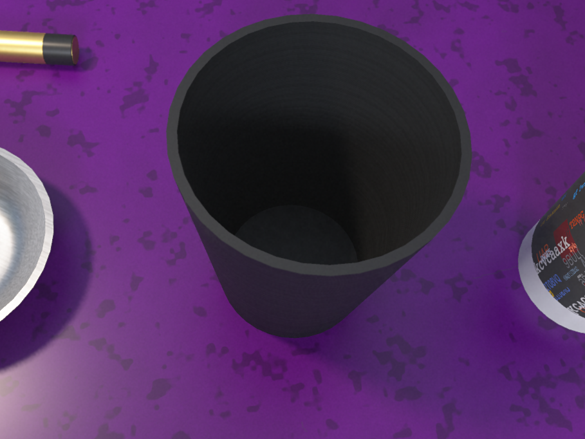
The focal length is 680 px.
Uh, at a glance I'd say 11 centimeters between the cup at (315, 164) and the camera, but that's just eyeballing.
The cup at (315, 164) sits 27 centimeters from the camera.
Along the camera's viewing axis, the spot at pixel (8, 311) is 25 centimeters out.
